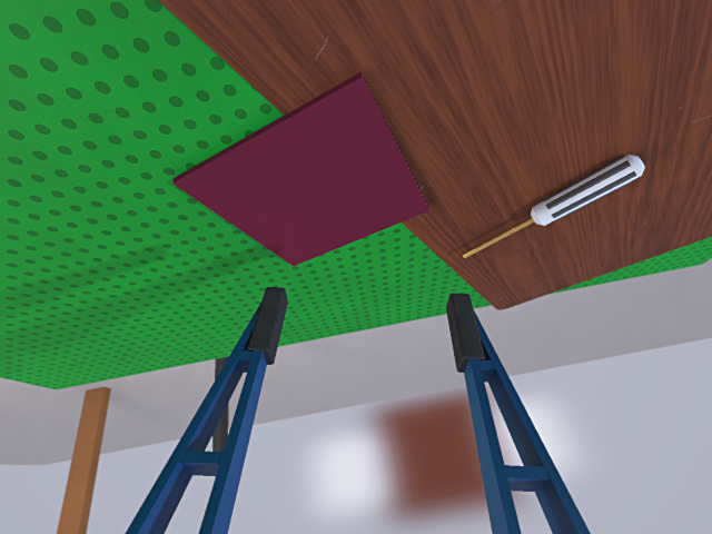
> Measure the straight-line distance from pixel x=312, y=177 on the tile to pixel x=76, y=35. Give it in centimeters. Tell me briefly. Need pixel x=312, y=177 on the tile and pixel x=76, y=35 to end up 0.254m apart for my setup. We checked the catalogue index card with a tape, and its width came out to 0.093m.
Roughly 9.2 cm.
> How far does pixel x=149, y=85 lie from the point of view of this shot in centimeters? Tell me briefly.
Looks like 12.4 cm.
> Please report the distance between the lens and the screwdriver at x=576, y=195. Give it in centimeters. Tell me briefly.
Estimated at 20.3 cm.
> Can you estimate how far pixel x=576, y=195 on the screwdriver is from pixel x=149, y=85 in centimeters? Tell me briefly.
Straight line: 21.2 cm.
